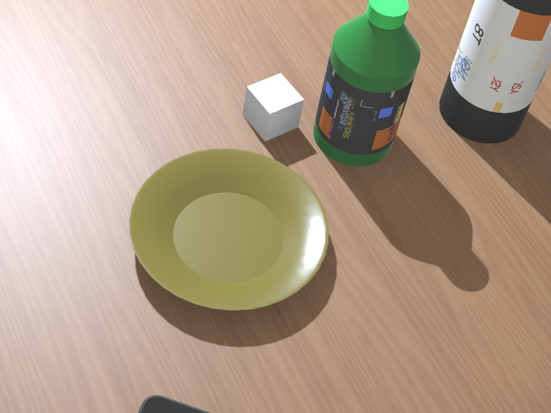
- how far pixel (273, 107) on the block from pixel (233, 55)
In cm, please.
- 10.4 cm
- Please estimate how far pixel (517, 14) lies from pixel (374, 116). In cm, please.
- 13.5 cm
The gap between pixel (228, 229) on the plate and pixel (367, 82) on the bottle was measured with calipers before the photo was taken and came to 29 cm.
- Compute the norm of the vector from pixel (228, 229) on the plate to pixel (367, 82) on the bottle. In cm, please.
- 29 cm
